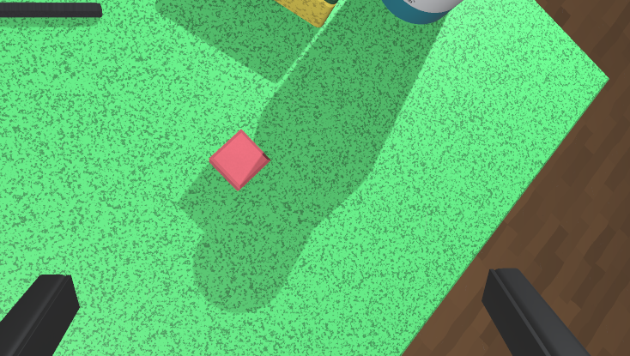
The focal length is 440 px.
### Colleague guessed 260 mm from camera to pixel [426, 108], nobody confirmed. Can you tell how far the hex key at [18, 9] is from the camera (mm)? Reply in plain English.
Approximately 191 mm.

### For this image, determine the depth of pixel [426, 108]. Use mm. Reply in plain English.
241 mm or so.

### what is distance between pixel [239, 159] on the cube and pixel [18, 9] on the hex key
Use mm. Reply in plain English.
It comes to 118 mm.

